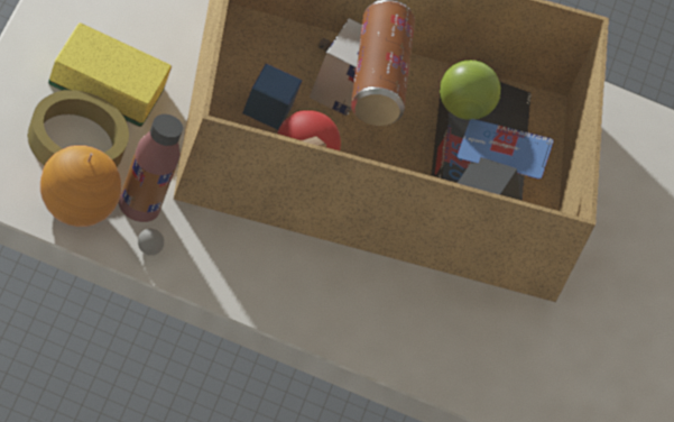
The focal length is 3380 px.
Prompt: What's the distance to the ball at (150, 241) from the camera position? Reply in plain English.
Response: Somewhere near 3.3 metres.

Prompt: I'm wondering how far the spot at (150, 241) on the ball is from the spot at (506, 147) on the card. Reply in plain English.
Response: I get 0.4 metres.

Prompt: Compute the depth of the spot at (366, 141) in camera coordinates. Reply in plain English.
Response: Looks like 3.5 metres.

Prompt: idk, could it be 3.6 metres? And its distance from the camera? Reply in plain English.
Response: That's 3.5 metres.

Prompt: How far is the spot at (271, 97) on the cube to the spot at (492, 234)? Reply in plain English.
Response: Roughly 0.3 metres.

